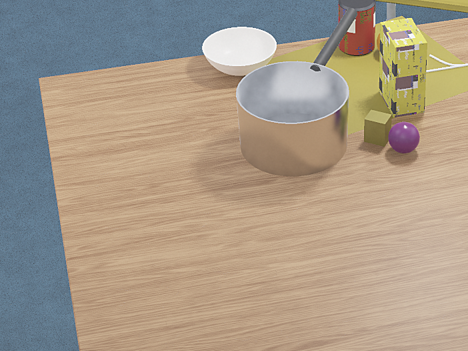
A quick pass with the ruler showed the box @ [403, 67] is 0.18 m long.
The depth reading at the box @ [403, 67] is 2.46 m.
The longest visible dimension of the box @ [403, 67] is 0.18 m.
